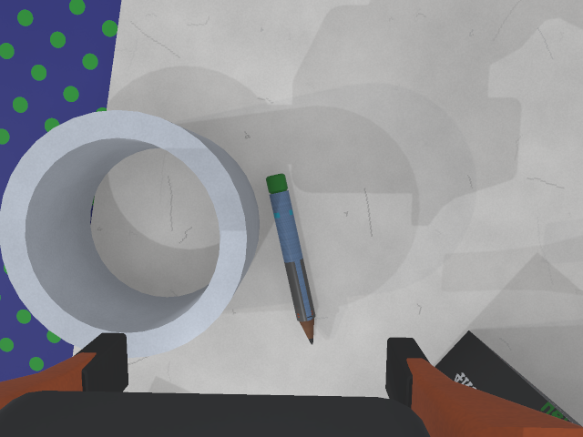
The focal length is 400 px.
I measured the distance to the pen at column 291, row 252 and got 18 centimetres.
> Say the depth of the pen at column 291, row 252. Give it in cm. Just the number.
18
